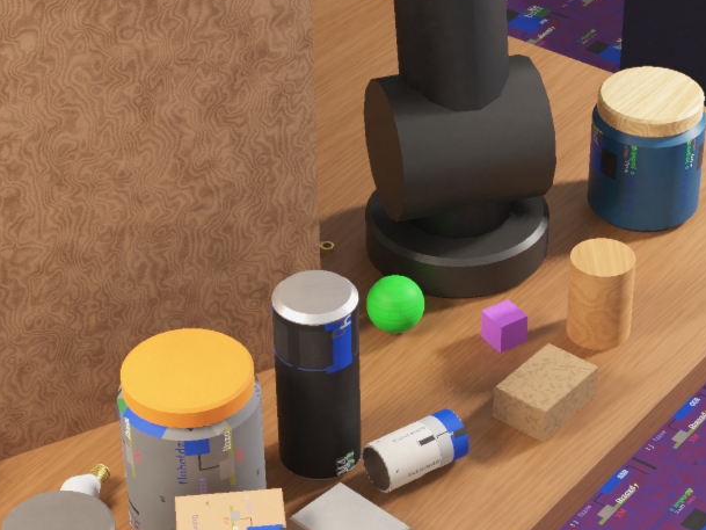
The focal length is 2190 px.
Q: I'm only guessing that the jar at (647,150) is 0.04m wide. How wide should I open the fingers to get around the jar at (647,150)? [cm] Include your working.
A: Distance from the camera ≈ 157.2 cm
Opposite edges: (590, 146), (703, 153)
Span in the image = √((703 - 590)² + (153 - 146)²) = 113 px
Real span = distance from the camera × span in the image / focal length = 157.2 × 113 / 2190 = 8.1 cm
